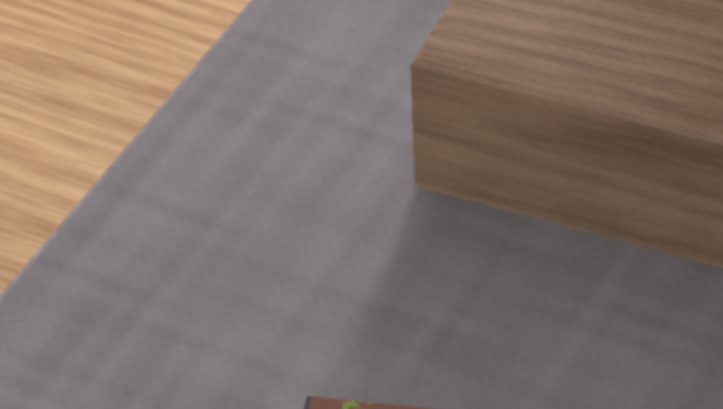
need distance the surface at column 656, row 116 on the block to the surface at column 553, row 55 20 mm
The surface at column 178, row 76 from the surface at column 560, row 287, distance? 1153 mm
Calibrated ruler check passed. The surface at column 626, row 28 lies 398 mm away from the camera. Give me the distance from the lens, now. 398 mm
